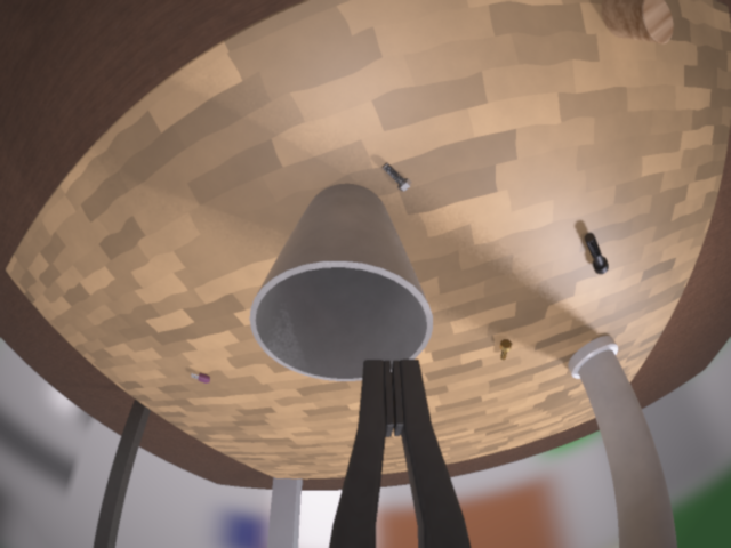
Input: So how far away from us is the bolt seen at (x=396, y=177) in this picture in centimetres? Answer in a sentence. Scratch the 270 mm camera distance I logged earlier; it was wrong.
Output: The distance from the camera to the bolt seen at (x=396, y=177) is 20.5 centimeters.
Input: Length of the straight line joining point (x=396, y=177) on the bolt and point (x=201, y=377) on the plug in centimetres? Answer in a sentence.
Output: A straight line from point (x=396, y=177) on the bolt to point (x=201, y=377) on the plug would be 37.5 centimeters long.
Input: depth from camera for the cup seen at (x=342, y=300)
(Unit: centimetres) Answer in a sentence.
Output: In camera coordinates, the cup seen at (x=342, y=300) has a depth of 21.7 centimeters.
